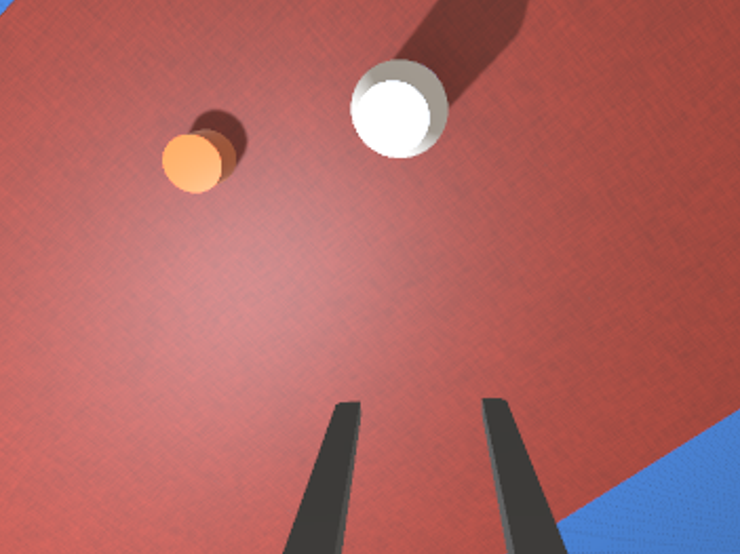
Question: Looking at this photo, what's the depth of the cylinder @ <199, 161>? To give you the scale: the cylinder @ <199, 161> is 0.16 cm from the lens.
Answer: It looks closer to 33.2 cm, so I'd double-check that 0.16 cm.

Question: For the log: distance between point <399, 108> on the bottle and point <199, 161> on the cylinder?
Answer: approx. 17.9 cm

